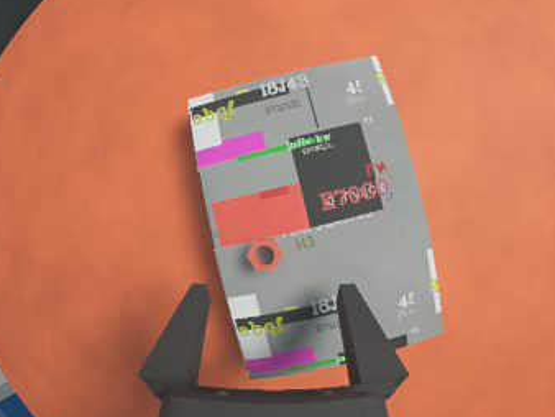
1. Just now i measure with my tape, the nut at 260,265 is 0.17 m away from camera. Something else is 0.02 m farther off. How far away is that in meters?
0.19 m.
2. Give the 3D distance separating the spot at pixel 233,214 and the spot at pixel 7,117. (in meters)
0.333 m.
